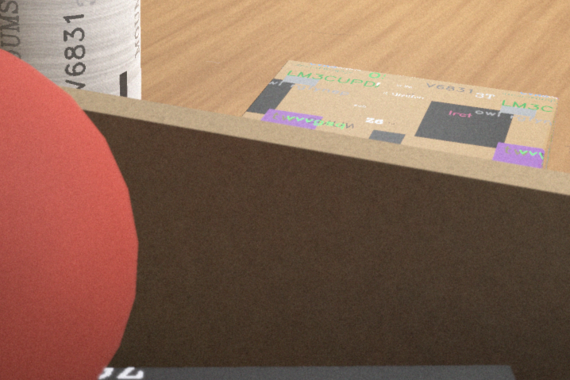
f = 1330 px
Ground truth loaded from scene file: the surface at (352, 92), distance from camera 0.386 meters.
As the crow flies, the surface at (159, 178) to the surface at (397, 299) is 0.06 meters.
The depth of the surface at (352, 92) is 0.386 meters.
